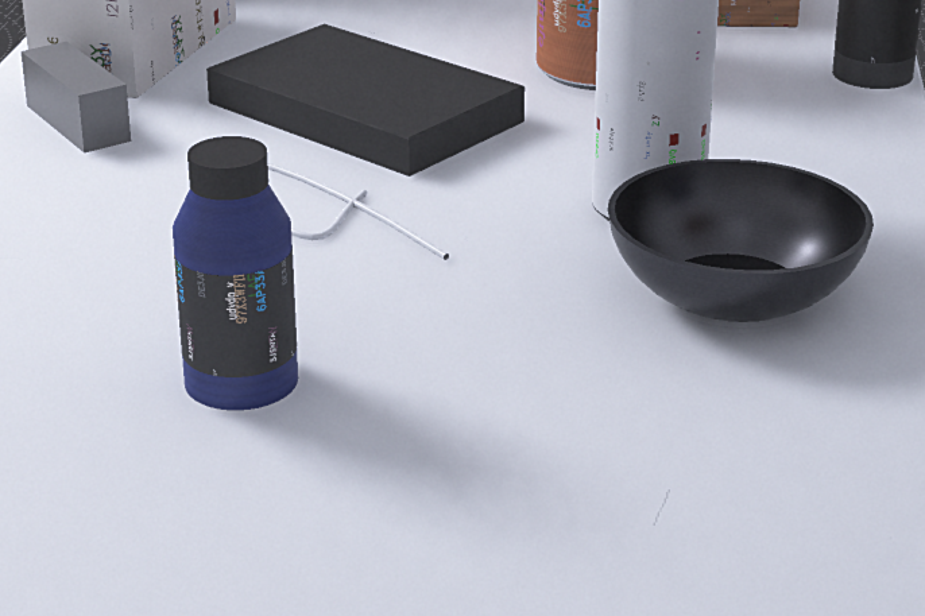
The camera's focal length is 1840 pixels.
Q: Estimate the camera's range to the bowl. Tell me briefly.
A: The bowl is at a depth of 824 mm.
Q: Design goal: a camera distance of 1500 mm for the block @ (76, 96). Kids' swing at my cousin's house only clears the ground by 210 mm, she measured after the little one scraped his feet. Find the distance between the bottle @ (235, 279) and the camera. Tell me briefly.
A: The depth at the bottle @ (235, 279) is 691 mm.
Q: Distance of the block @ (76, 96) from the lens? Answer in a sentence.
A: The block @ (76, 96) has a depth from the camera of 928 mm.
